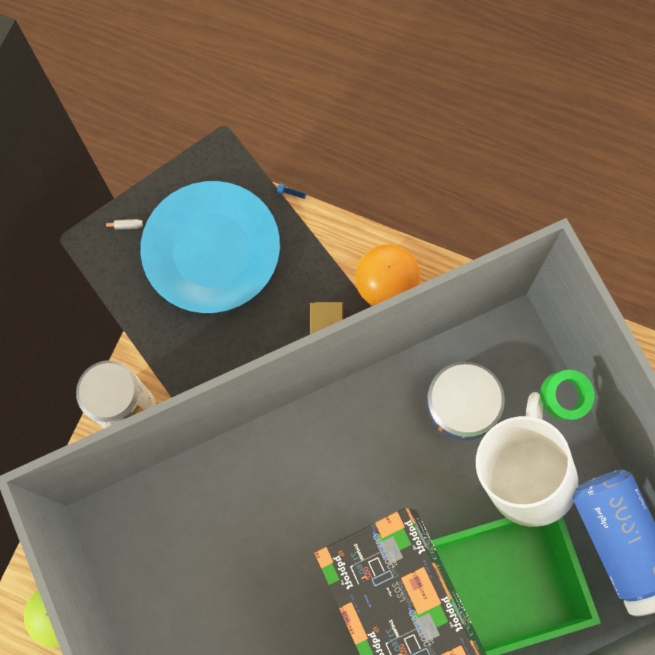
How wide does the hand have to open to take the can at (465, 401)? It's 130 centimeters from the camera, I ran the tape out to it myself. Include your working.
Distance ≈ 130.0 cm (as stated)
Opposite edges: (426, 401), (503, 401)
Apparent size = 503 − 426 = 77 px
Focal length ≈ 1060 px
Real size = distance × apparent size / focal length = 130.0 × 77 / 1060 = 9.4 cm
